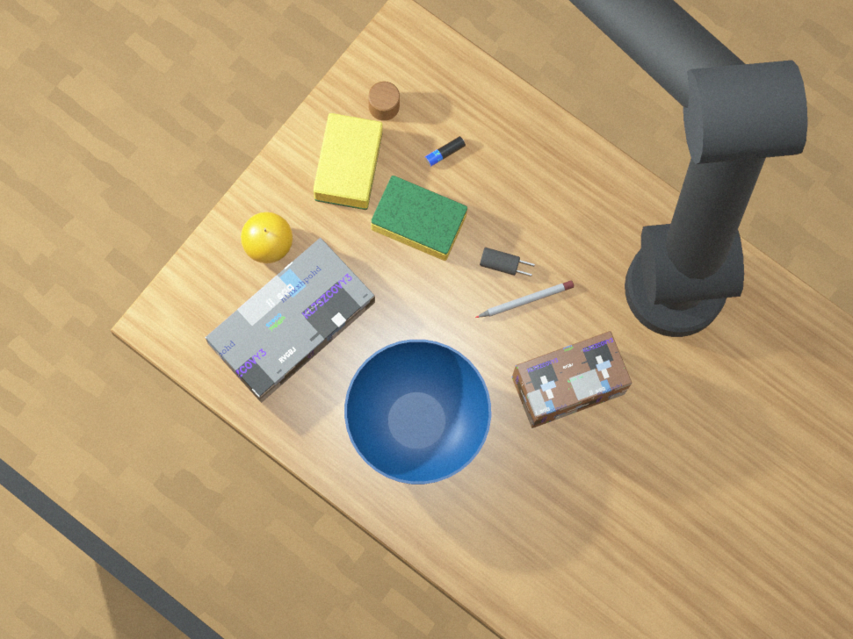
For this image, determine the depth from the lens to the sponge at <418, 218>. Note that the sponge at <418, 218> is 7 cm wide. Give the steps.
Physical size: about 7.0 cm (your figure)
Opposite edges: (407, 245), (430, 191)
Size in pixels = sqrt((430 - 407)^2 + (245 - 191)^2) = 59 px
Focal length: about 1850 px
Distance from the camera = focal length * physical size / size in pixels = 1850 * 7.0 / 59 = 219.5 cm
